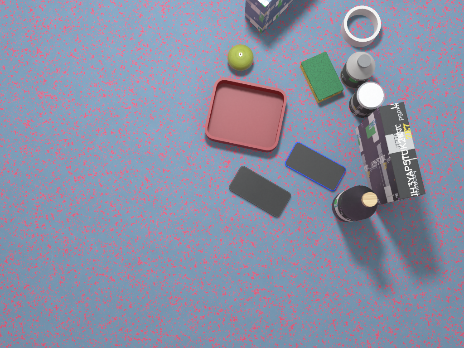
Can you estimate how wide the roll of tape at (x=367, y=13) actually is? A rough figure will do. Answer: ~0.1 m.
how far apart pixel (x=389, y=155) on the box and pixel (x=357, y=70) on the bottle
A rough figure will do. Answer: ~0.3 m.
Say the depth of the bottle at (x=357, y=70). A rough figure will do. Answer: ~1.7 m.
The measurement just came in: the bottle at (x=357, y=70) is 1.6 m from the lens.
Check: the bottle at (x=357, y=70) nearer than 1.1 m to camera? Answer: No.
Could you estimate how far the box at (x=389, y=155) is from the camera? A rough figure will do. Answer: ~1.4 m.
